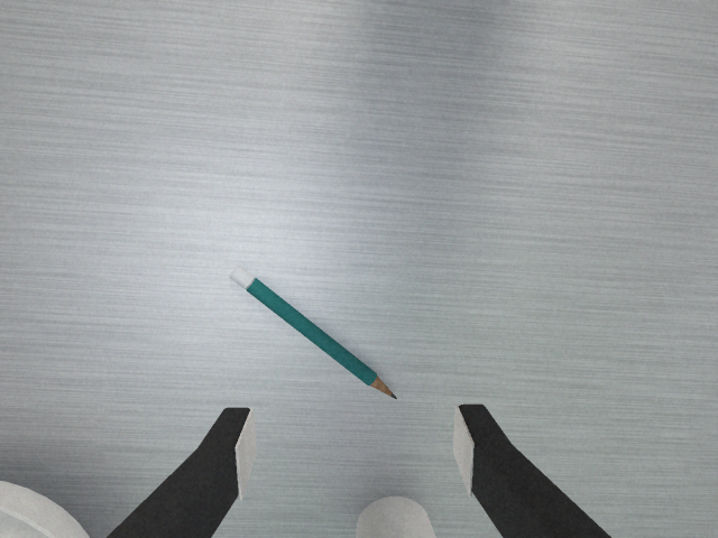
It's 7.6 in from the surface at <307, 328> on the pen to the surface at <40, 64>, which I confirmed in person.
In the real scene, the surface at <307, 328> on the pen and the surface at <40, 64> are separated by 7.6 in, point to point.
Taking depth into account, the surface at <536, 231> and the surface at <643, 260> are 2.7 in apart.
